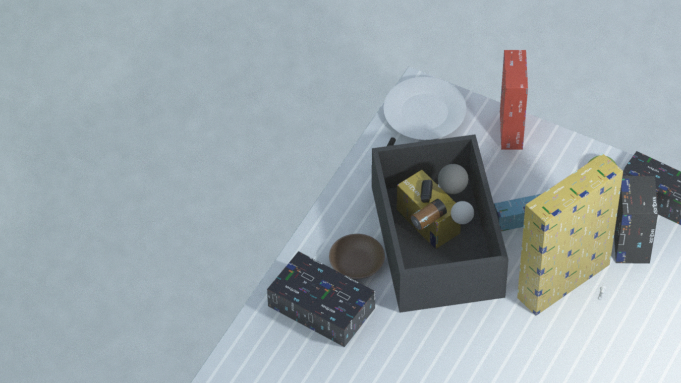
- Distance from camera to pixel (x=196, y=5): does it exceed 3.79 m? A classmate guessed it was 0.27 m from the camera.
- yes
